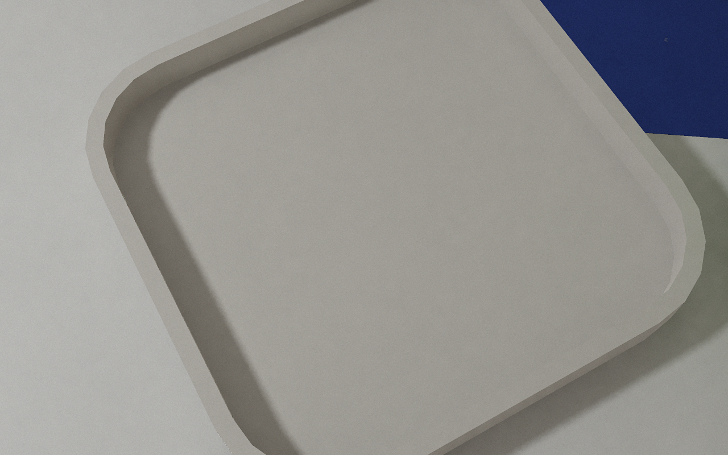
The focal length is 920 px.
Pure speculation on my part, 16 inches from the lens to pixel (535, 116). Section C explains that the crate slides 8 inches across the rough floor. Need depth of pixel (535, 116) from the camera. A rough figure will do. 13 inches.
